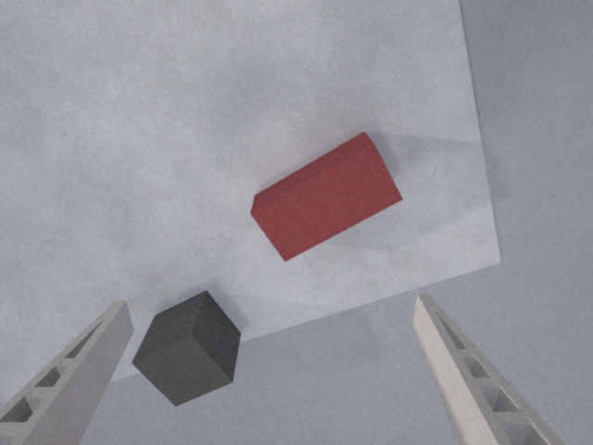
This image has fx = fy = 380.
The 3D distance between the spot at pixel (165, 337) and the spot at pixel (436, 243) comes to 176 mm.
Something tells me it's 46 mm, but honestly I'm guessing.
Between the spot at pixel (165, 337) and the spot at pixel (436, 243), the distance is 176 mm.
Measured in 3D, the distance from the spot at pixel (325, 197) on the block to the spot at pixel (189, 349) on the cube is 117 mm.
